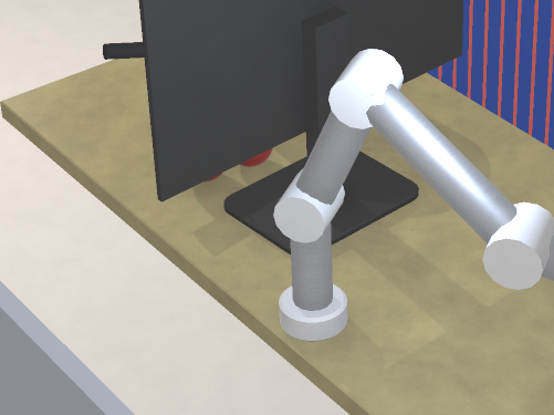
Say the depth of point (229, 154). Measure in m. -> 2.09 metres.
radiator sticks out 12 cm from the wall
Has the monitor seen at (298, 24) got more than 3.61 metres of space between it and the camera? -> No.
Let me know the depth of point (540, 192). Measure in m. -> 2.24 metres.
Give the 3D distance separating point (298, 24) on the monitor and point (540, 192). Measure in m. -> 0.42 metres.
